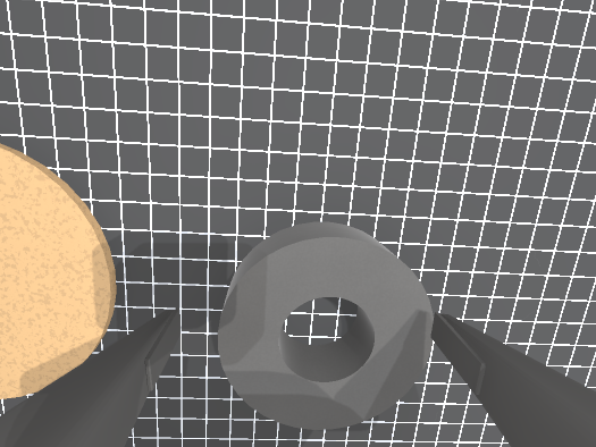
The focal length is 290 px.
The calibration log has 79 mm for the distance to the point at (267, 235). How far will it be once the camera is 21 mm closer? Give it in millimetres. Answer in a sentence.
It works out to 58 mm.
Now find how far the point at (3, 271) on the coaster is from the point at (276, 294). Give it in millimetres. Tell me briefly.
Straight line: 72 mm.
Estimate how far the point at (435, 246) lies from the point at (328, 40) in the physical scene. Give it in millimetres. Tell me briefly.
Straight line: 62 mm.
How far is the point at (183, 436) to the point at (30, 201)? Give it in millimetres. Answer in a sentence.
I get 84 mm.
